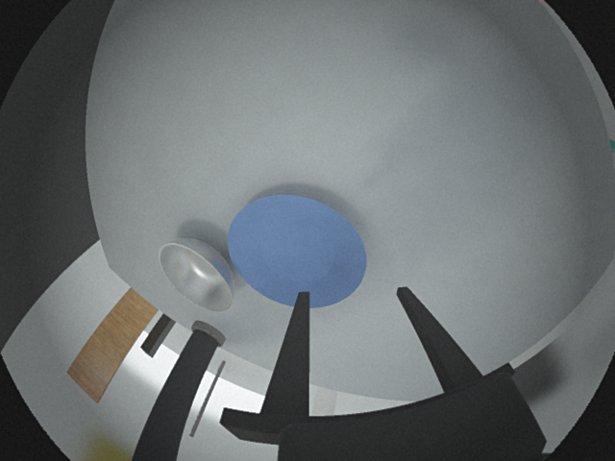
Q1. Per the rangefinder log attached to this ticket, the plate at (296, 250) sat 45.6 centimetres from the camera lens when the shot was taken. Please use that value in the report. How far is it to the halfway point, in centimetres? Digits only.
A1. 22.8

